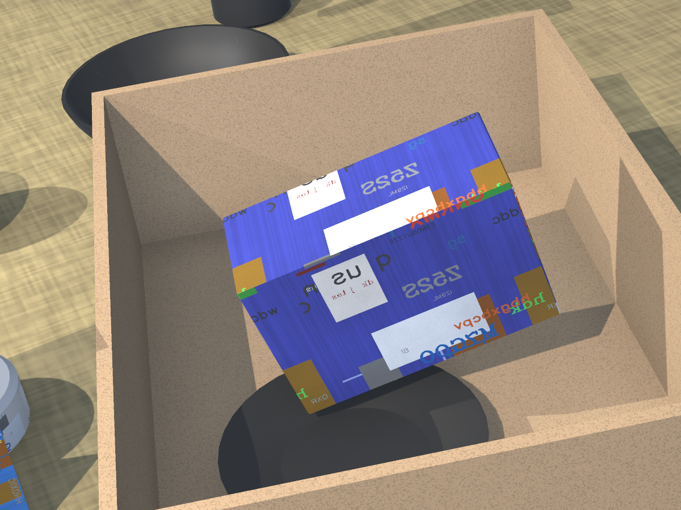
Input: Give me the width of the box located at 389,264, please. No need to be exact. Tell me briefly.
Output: The box located at 389,264 has a width of 6 inches.
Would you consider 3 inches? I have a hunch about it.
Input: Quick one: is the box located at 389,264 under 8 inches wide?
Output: yes
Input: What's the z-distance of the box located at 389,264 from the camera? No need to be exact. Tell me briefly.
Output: The depth of the box located at 389,264 is 28 inches.
